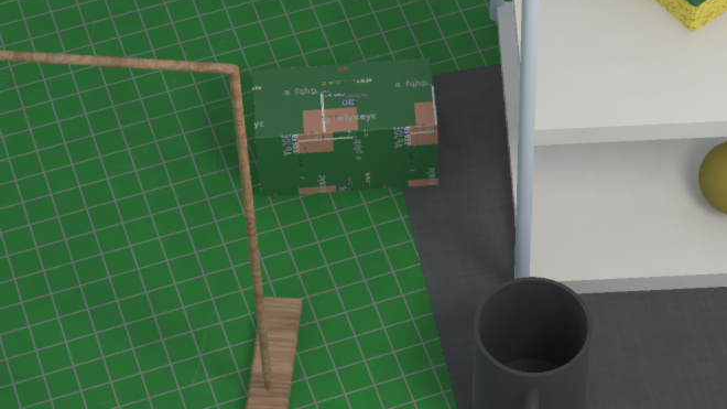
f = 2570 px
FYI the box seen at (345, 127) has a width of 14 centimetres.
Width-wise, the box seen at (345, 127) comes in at 14 centimetres.
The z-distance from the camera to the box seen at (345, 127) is 197 centimetres.
